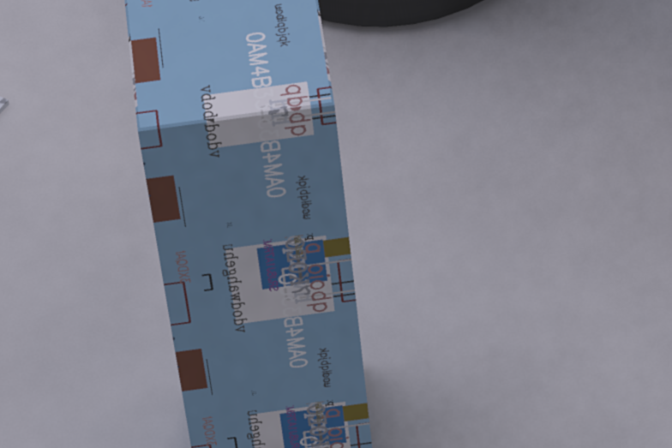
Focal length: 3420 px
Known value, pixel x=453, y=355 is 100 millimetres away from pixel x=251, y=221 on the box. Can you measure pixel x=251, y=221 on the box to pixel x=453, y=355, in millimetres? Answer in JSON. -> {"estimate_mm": 100}
